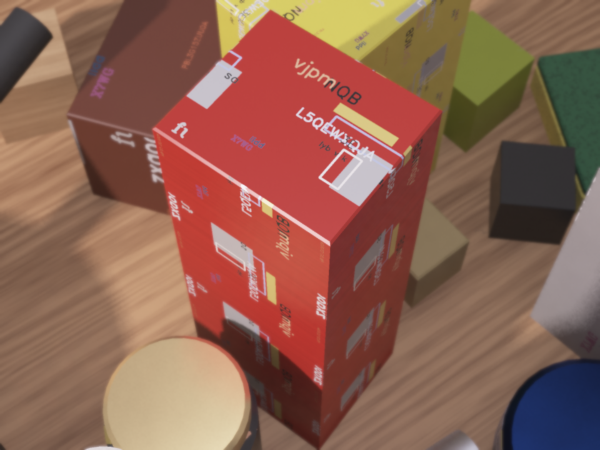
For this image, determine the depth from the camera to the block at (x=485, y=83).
558mm
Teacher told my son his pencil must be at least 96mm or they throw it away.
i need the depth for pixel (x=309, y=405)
461mm
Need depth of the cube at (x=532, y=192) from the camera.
534mm
